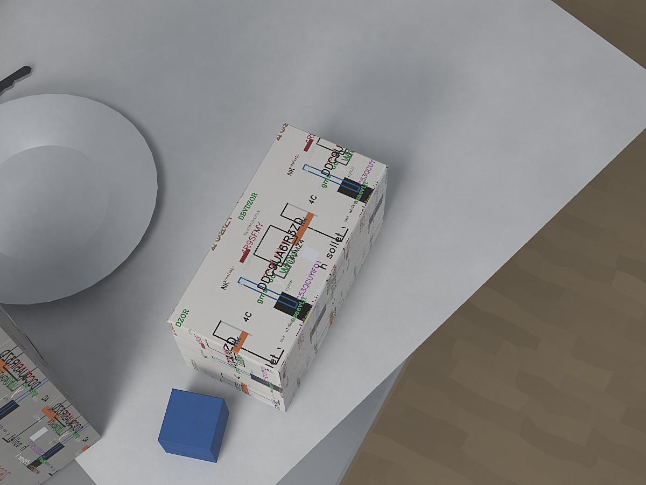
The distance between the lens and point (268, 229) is 0.49 metres.
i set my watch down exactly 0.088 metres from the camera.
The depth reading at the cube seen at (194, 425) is 0.49 metres.
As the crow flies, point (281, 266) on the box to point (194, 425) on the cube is 0.1 metres.
